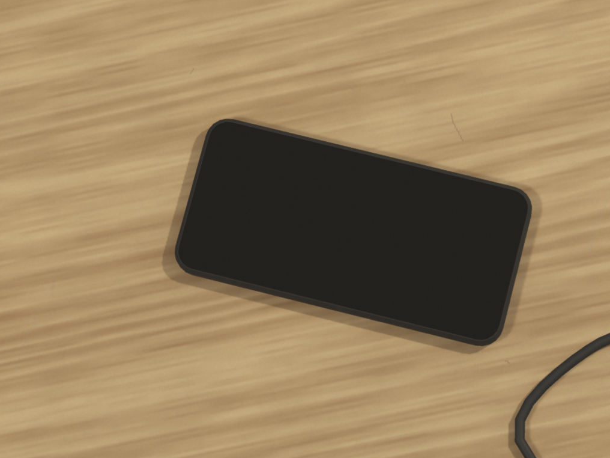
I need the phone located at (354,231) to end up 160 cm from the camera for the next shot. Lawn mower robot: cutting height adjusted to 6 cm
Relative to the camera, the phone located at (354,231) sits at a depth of 106 cm.
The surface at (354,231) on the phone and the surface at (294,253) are 3 cm apart.
